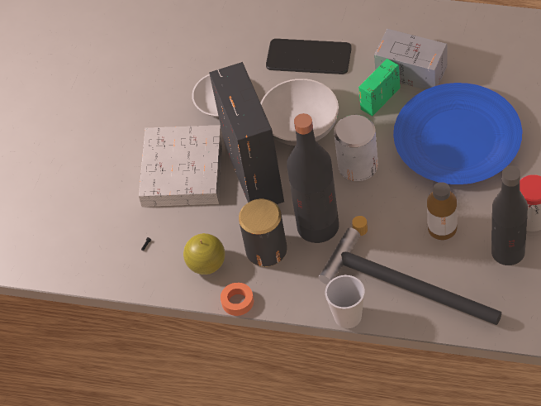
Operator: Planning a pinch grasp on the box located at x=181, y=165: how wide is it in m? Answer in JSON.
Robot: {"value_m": 0.15}
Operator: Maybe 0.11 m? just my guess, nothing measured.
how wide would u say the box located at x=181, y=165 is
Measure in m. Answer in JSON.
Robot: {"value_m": 0.15}
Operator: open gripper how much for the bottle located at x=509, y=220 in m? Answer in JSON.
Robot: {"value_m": 0.06}
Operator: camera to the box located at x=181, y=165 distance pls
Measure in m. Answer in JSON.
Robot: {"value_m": 2.8}
